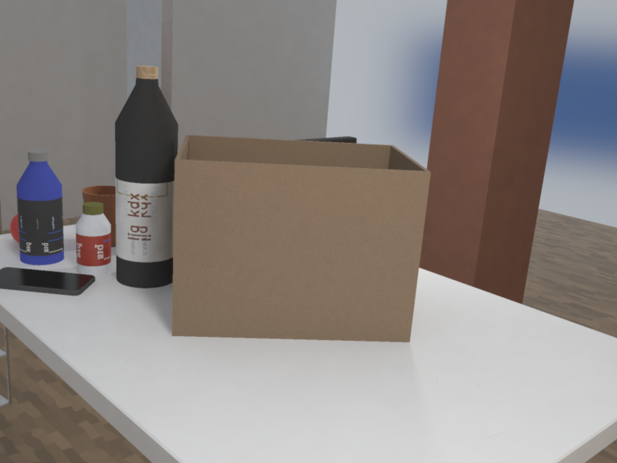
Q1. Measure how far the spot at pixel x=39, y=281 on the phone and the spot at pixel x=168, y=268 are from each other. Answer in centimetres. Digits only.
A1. 18.1

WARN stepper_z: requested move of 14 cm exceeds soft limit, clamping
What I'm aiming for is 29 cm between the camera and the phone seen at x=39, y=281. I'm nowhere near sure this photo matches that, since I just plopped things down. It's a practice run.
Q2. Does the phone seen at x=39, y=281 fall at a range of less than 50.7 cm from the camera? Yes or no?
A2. No

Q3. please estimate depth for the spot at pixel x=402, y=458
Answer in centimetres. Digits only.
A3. 63.6

